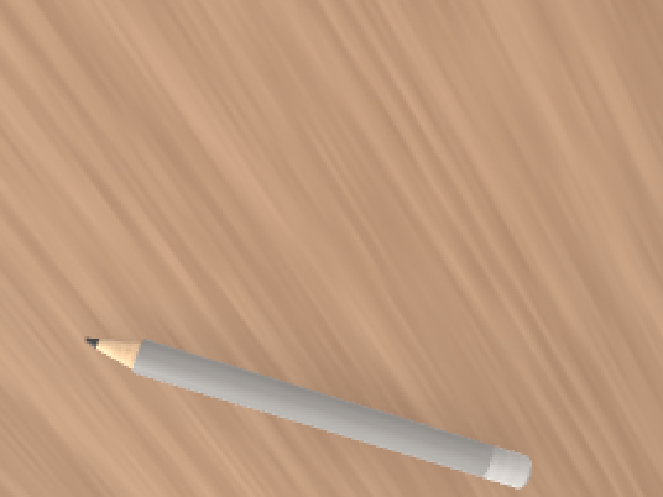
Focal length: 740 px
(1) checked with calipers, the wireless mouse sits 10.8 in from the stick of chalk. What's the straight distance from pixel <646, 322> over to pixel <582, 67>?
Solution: roughly 2.3 in
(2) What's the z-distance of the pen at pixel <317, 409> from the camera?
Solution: Close to 6.5 in.
